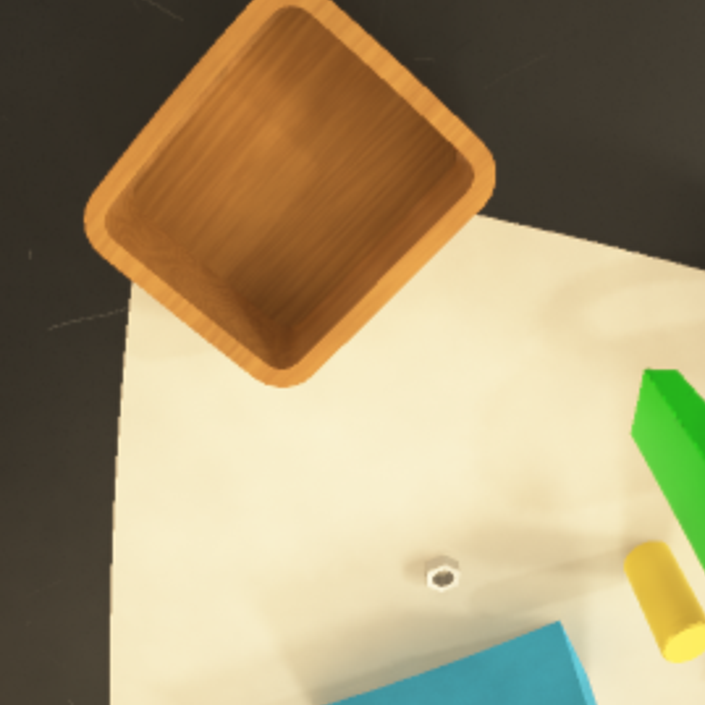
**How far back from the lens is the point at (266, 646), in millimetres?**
315 mm.

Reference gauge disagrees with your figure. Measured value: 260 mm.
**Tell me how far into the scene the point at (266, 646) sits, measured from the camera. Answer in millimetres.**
260 mm.

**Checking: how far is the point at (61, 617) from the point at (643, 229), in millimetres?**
237 mm.

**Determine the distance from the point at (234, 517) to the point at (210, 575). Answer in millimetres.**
27 mm.

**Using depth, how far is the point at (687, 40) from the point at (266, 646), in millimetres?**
239 mm.

